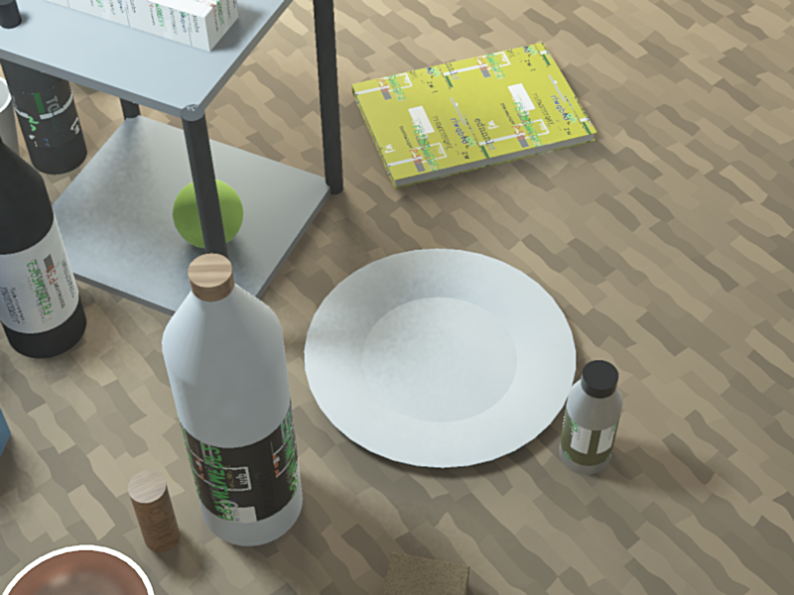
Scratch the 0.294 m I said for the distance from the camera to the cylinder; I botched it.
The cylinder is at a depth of 1.05 m.
